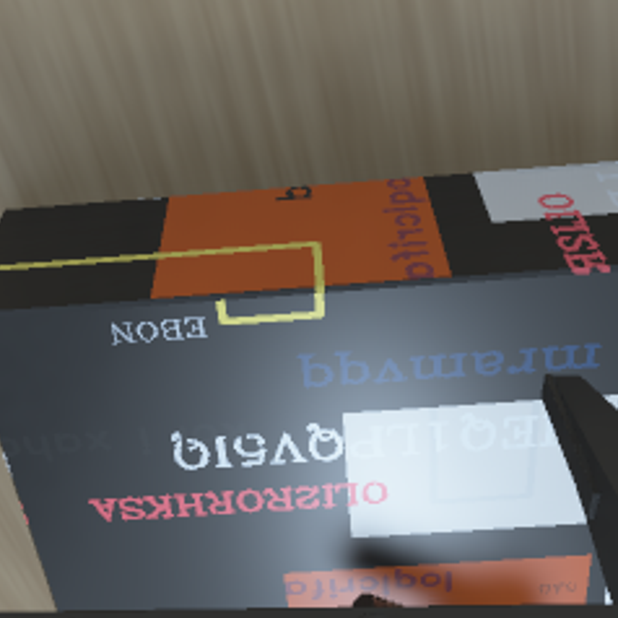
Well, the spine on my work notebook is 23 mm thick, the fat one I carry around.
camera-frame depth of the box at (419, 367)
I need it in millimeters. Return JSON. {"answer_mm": 176}
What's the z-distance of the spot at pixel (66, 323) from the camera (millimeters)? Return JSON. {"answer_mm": 166}
